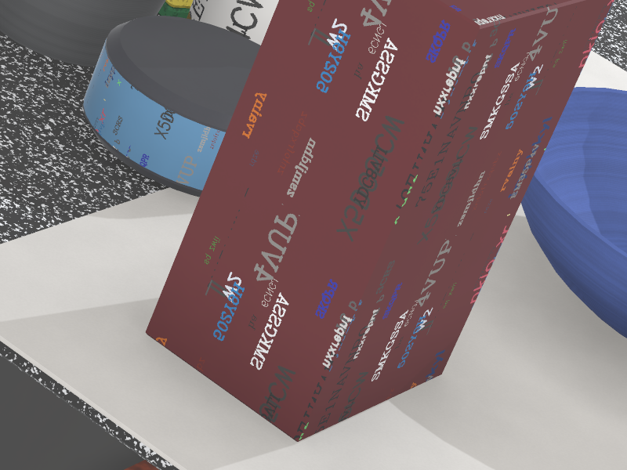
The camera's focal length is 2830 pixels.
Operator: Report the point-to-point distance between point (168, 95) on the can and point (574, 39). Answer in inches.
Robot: Around 6.9 in, point to point.
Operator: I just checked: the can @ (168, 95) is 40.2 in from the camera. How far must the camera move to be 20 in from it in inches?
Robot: That comes to 20.2 in.
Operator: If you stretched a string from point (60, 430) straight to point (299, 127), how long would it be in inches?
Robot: 51.5 in
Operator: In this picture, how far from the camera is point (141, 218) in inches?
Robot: 39.6 in from the camera.
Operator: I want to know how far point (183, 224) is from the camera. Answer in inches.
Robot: 39.9 in from the camera.
